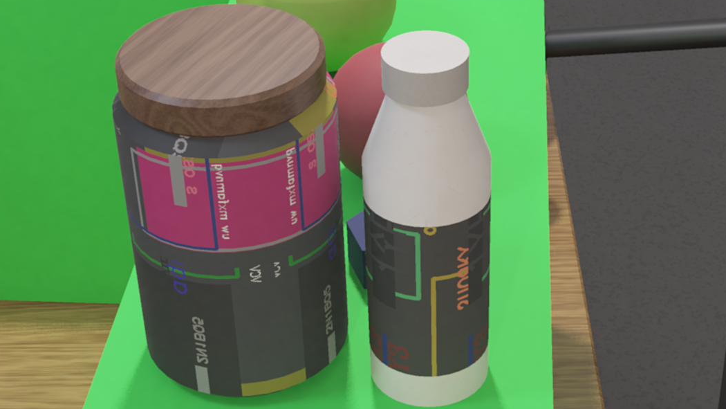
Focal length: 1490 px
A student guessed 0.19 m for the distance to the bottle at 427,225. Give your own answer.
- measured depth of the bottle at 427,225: 0.519 m.
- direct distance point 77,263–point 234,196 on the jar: 0.504 m.
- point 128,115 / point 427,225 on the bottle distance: 0.112 m.
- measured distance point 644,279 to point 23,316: 1.267 m.
